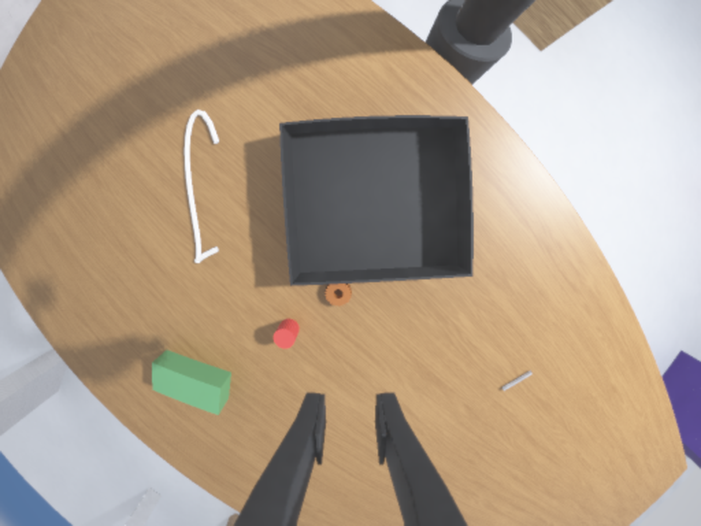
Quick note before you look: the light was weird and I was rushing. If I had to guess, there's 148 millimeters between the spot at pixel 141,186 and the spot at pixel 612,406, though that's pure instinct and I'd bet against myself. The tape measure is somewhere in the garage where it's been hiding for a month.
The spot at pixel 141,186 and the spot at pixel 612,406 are 774 millimeters apart.
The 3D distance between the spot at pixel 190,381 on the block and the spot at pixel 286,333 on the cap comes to 141 millimeters.
